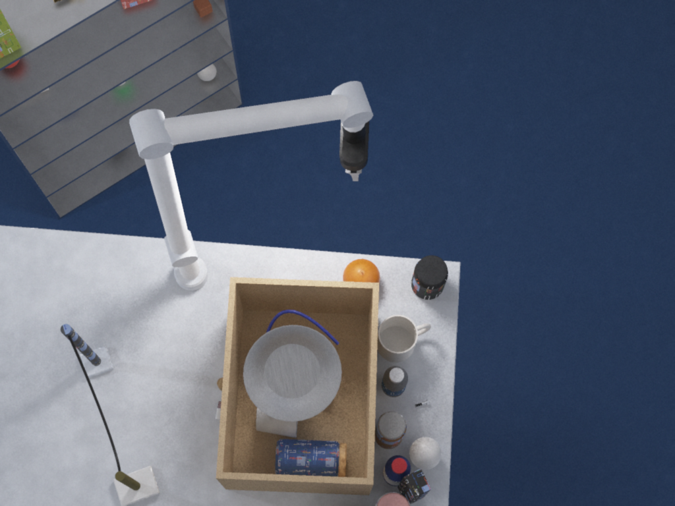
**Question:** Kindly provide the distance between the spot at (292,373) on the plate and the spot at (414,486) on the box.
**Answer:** 0.34 m

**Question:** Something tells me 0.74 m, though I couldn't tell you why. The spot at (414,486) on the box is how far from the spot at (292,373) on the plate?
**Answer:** 0.34 m

